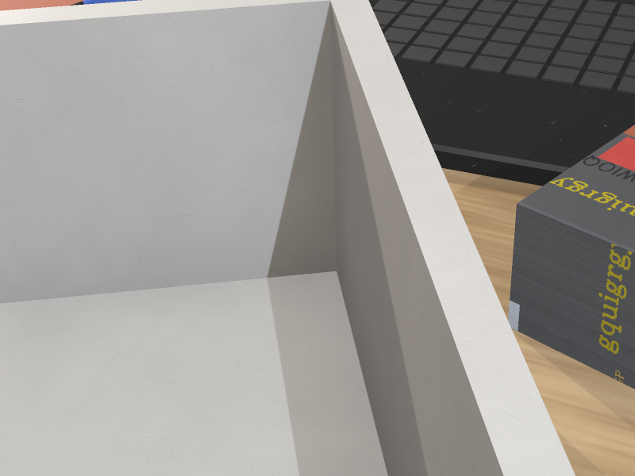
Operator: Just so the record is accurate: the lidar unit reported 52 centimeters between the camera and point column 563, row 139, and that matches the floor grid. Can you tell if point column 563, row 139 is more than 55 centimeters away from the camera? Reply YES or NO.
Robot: NO
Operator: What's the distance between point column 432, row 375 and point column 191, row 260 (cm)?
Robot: ~19 centimeters
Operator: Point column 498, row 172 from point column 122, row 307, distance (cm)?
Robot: ~17 centimeters
